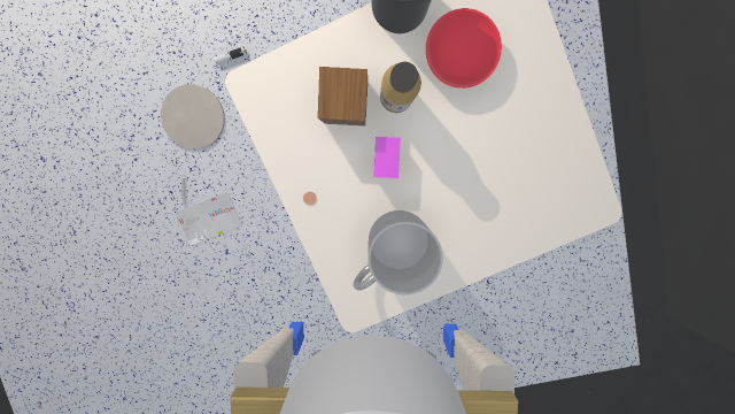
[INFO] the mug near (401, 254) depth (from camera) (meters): 0.512
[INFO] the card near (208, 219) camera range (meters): 0.511
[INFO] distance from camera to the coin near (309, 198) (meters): 0.504
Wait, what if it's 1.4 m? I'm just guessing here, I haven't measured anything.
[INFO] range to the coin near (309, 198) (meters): 0.504
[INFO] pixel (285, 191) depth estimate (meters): 0.505
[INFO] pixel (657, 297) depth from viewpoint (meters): 0.671
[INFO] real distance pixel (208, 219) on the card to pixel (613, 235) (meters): 0.6
